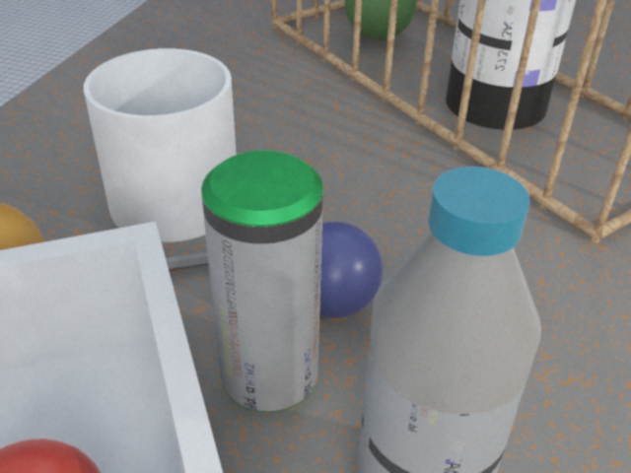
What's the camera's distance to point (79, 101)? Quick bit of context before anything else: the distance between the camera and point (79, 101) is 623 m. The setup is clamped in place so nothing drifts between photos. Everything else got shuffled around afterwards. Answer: It looks closer to 623 mm, so I'd double-check that 623 m.
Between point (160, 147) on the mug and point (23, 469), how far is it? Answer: 213 mm.
